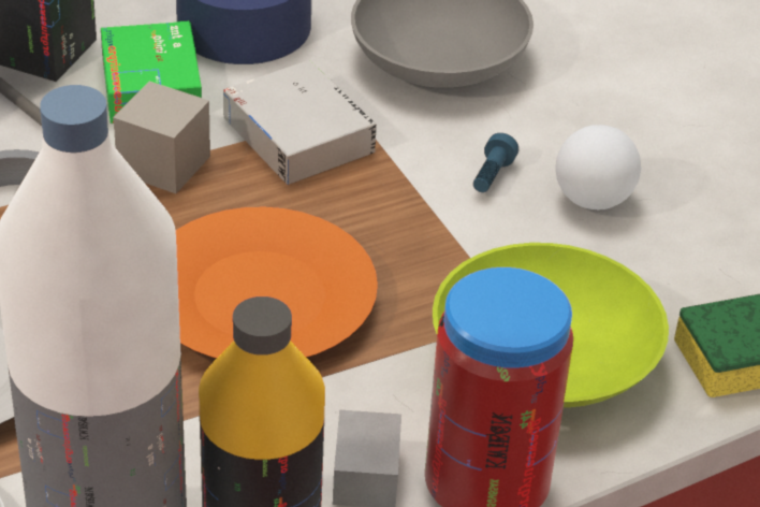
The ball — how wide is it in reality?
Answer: About 0.055 m.
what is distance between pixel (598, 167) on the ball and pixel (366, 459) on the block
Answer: About 0.297 m.
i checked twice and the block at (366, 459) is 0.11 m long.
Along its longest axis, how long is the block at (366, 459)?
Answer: 0.11 m.
